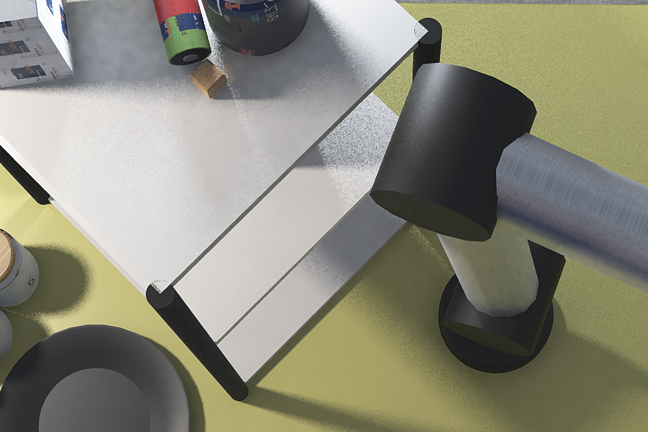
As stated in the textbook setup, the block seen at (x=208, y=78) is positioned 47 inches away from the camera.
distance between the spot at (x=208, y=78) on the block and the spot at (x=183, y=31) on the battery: 1.6 inches
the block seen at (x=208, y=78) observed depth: 47 inches
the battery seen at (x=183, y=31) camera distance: 46.8 inches
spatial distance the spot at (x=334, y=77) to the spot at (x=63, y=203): 15.8 inches
